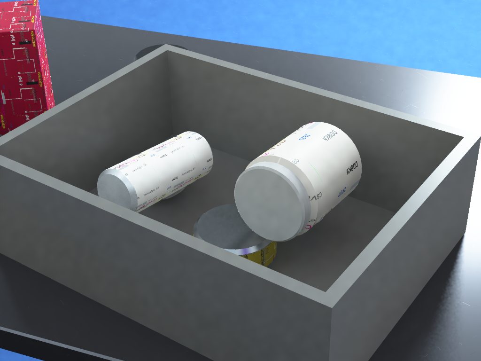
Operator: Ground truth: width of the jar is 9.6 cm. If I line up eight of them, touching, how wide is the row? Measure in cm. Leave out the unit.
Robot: 76.8
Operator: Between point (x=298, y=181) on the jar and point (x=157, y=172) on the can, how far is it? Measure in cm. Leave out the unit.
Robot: 18.3
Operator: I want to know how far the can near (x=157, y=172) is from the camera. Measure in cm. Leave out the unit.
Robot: 98.4
